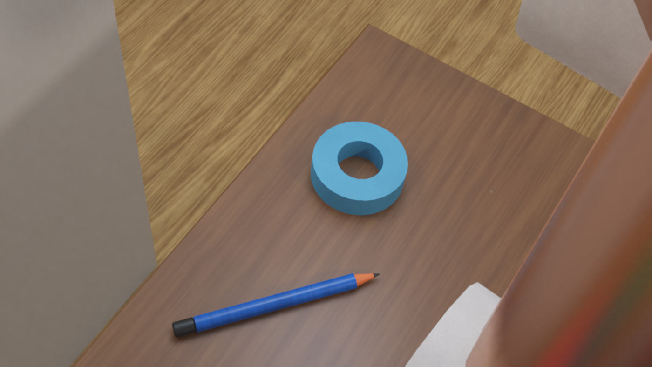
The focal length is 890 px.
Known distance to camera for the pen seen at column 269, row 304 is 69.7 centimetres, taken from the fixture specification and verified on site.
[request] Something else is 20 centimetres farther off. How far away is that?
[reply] 89.7 centimetres
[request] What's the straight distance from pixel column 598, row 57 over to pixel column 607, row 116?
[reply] about 170 centimetres
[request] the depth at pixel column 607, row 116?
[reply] about 206.5 centimetres
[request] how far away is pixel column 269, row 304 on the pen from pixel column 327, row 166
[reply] about 13.3 centimetres
